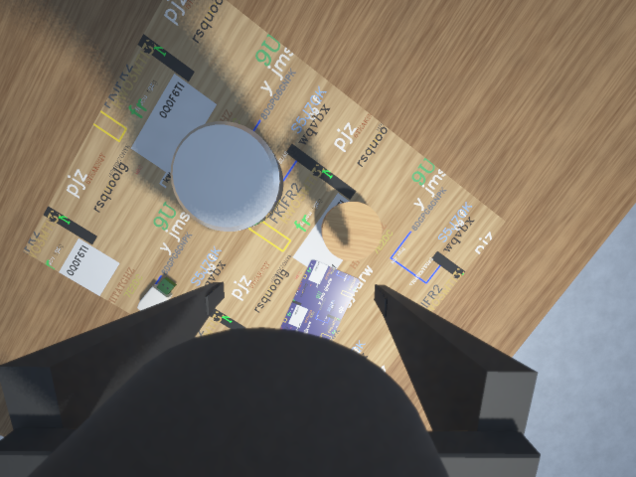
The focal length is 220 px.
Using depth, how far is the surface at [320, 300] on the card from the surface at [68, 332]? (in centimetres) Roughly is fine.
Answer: Roughly 26 centimeters.
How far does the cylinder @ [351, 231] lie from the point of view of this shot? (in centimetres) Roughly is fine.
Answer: Maybe 19 centimeters.
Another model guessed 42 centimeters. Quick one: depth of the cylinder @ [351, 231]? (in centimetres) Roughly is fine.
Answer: Estimated at 19 centimeters.
